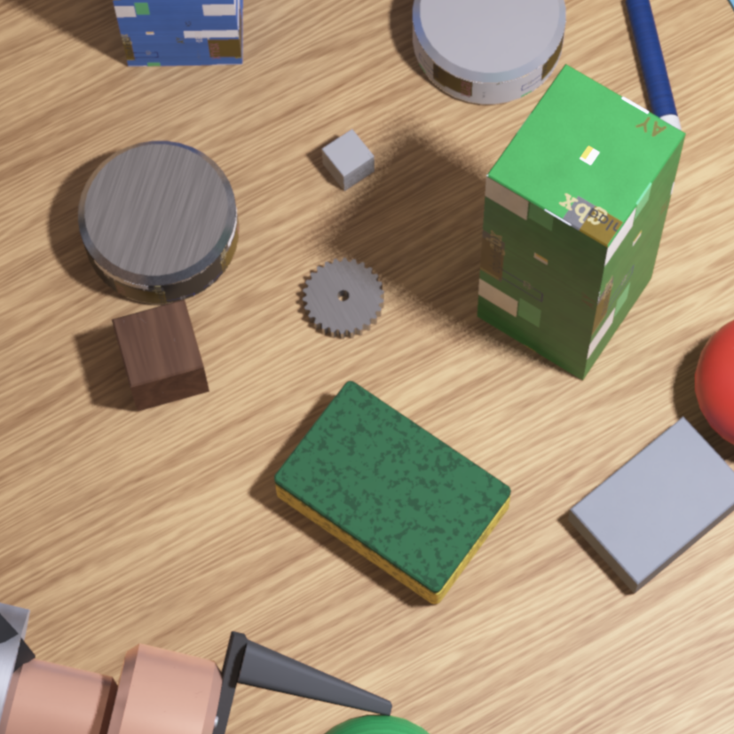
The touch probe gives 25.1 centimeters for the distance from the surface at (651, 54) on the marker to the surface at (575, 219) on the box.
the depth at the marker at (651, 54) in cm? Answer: Roughly 138.8 centimeters
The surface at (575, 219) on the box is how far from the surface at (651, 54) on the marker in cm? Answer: 25.1 centimeters
